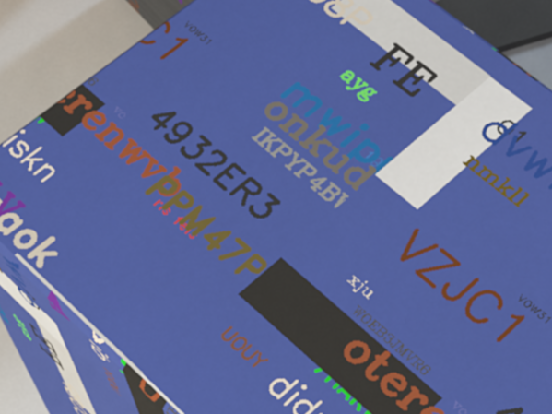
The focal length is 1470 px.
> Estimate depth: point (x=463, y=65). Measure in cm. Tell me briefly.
About 19 cm from the camera.
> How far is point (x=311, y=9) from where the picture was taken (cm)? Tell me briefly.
Depth: 19.7 cm.
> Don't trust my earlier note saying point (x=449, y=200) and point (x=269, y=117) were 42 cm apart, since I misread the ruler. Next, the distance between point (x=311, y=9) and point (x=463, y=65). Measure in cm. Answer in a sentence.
It's about 2.2 cm.
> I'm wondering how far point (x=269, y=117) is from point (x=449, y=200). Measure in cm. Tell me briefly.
About 2.6 cm.
